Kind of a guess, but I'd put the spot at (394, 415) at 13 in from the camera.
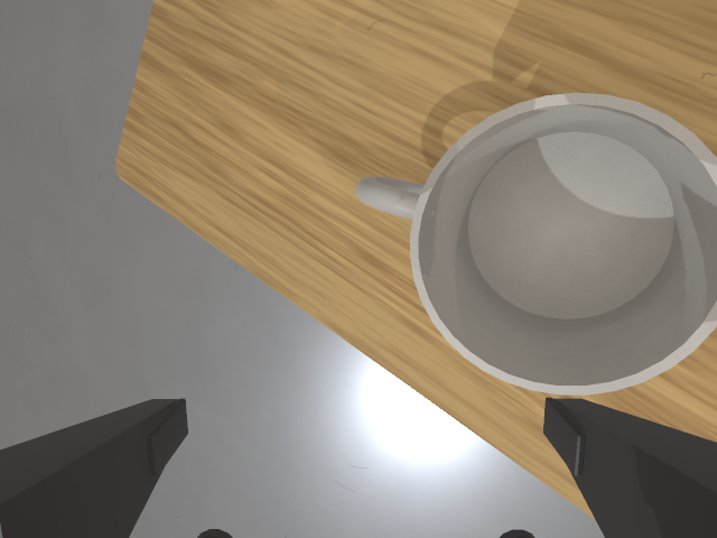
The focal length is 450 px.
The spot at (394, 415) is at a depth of 10 in.
